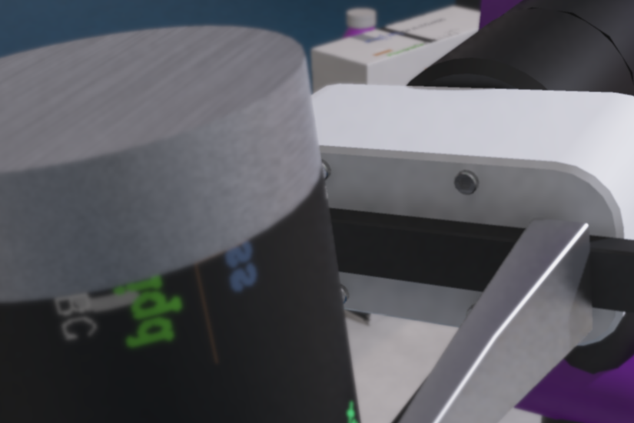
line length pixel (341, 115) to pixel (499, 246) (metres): 0.056
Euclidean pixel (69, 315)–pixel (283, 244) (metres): 0.026
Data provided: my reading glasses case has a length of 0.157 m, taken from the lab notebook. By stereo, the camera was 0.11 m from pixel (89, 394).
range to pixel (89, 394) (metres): 0.11
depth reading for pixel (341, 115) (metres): 0.223
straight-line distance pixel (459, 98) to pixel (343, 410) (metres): 0.107
